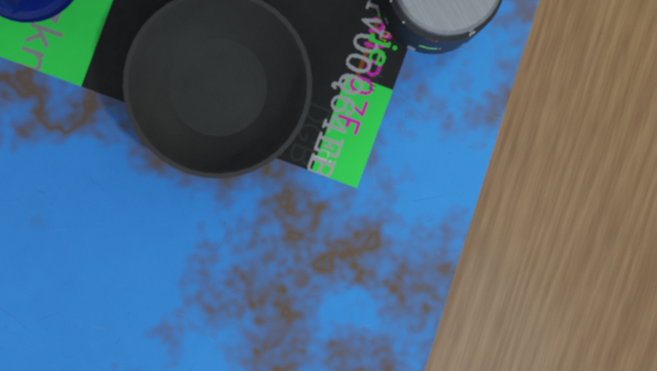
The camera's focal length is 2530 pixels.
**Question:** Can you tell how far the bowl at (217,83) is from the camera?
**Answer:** approximately 1.56 meters

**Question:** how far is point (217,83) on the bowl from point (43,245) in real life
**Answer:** approximately 0.15 meters

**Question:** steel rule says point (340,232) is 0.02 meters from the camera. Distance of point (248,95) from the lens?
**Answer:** approximately 1.56 meters

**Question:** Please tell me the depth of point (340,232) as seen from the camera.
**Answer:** About 1.57 meters, going by the photo. Is 0.02 meters a typo?

